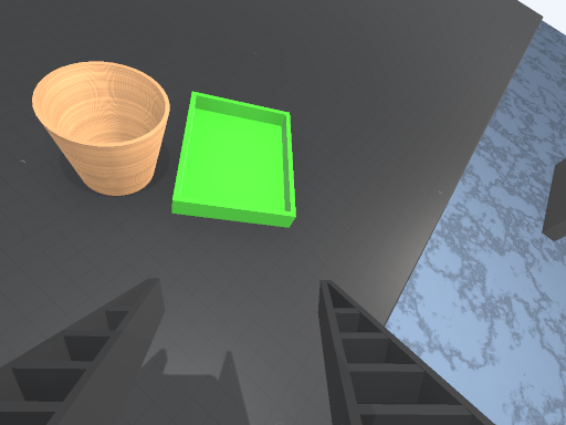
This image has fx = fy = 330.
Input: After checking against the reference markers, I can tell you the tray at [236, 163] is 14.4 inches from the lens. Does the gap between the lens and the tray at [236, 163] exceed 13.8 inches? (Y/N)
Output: Y.
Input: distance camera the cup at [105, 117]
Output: 12.2 inches.
